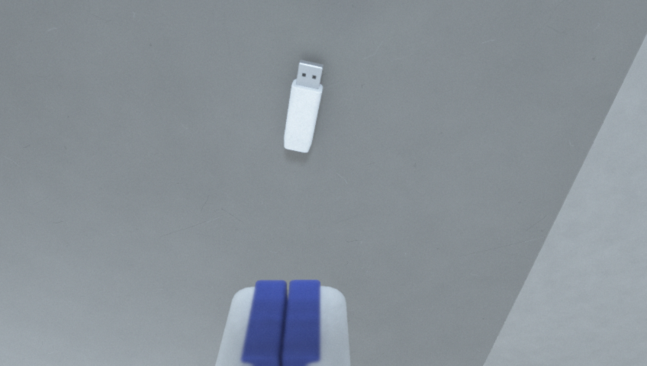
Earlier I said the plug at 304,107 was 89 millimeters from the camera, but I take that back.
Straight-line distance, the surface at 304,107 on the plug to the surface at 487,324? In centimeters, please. Looks like 24.9 cm.
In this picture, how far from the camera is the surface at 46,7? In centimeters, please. Looks like 20.6 cm.
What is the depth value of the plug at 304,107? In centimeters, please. Roughly 21.6 cm from the viewpoint.
